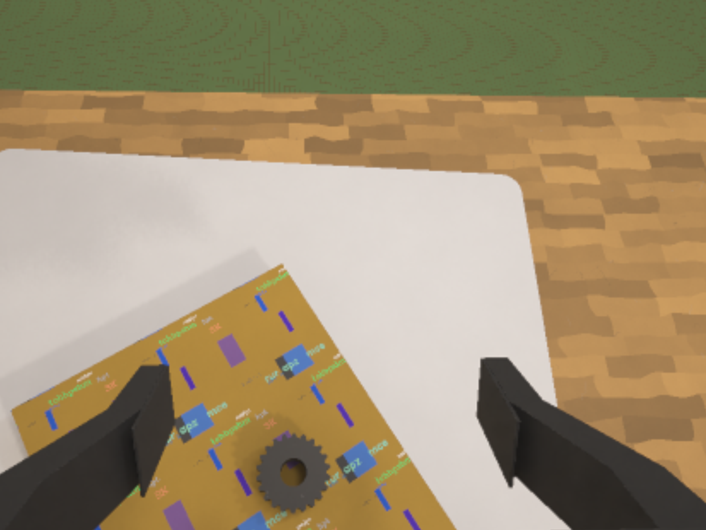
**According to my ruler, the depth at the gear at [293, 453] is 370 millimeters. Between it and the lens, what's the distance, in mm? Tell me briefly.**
The camera is separated from the gear at [293, 453] by 370 millimeters.

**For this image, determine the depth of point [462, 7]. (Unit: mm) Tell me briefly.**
Relative to the camera, point [462, 7] sits at a depth of 2206 millimeters.

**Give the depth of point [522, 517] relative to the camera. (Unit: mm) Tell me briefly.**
In camera coordinates, point [522, 517] has a depth of 418 millimeters.

